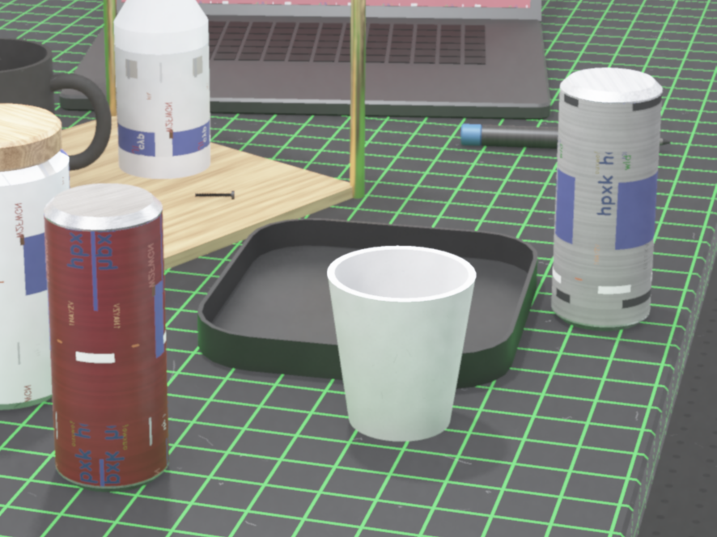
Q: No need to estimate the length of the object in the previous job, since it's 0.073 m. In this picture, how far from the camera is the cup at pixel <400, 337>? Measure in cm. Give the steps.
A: Physical size ≈ 9.7 cm
Endpoints: (401, 247), (401, 441)
Size in pixels = 441 − 247 = 194 px
Focal length ≈ 2080 px
Distance = focal length × physical size ÷ size in pixels = 2080 × 9.7 ÷ 194 = 104.0 cm
